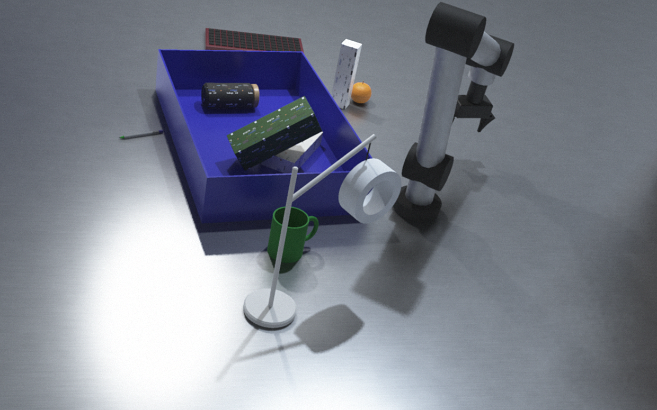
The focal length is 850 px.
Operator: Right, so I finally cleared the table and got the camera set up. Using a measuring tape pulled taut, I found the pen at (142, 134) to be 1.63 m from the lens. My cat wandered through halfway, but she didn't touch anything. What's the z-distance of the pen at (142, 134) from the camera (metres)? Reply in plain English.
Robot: That's 1.63 m.
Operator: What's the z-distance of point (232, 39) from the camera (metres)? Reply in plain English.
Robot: That's 2.03 m.
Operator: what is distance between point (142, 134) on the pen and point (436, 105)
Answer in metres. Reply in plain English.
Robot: 0.58 m
